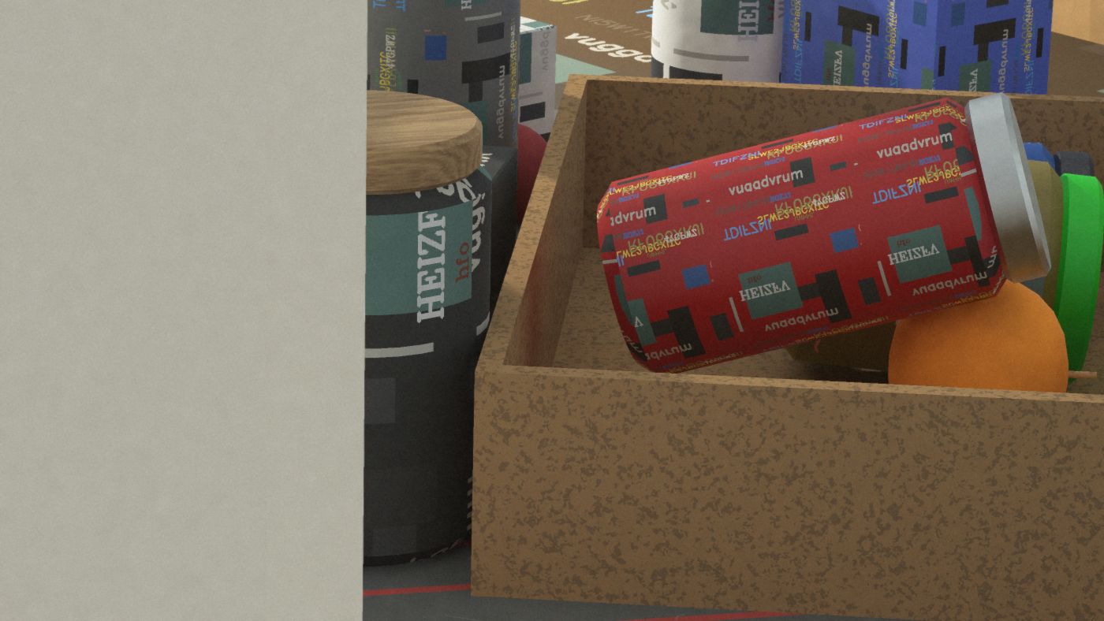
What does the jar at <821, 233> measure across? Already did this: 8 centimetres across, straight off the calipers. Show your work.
Real size = 8.0 cm (given)
No estimate is needed, so the answer is 8.0 cm.
